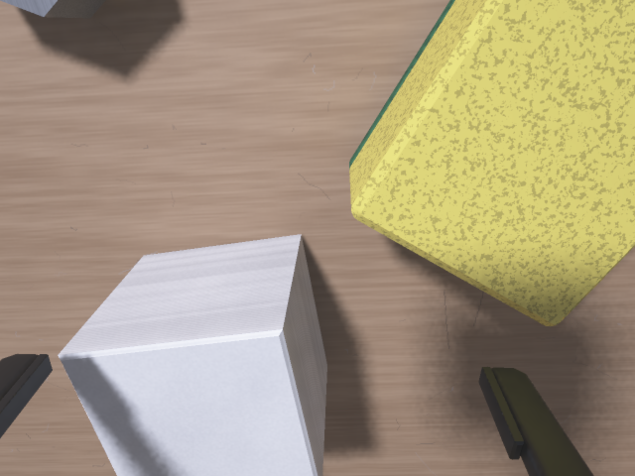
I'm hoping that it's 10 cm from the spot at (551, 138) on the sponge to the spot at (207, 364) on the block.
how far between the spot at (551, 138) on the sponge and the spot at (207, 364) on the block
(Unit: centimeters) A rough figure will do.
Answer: 8
